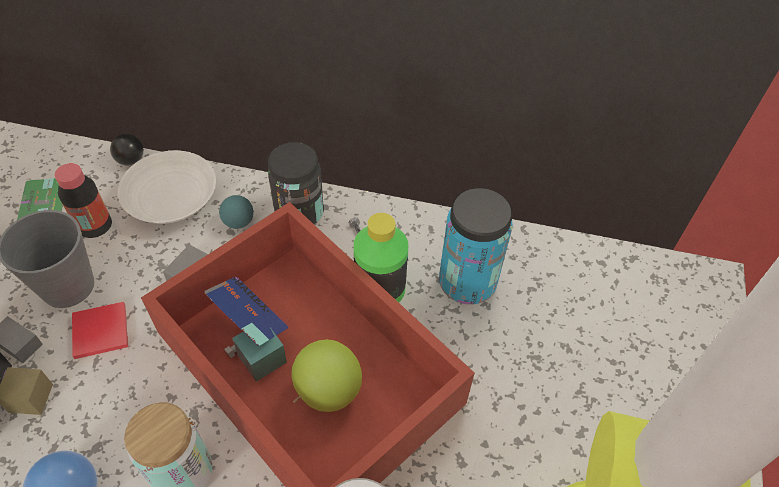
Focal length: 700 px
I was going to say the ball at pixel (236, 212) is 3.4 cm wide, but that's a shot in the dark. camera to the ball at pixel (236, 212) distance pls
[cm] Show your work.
Real size ≈ 4.2 cm
Edges: (219, 212), (253, 212)
Apparent size = 253 - 219 = 34 px
Depth = focal length · real size / apparent size = 700 · 4.2 / 34 = 86.5 cm
